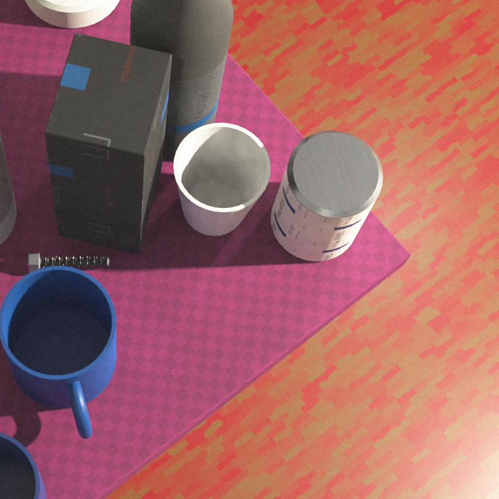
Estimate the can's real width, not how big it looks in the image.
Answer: ~2.8 inches
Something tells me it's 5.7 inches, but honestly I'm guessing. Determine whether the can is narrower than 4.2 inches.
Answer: yes
